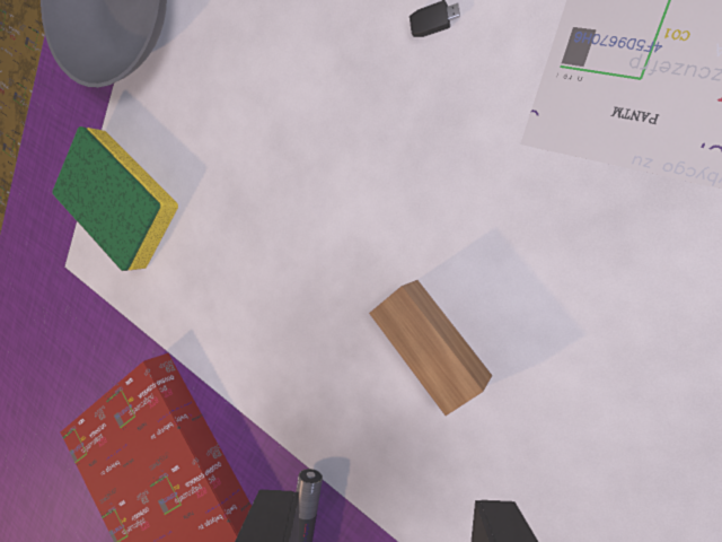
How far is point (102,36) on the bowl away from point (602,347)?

45.5 cm.

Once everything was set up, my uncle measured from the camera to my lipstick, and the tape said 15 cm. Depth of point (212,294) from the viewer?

39 cm.

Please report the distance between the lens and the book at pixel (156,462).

40.3 cm.

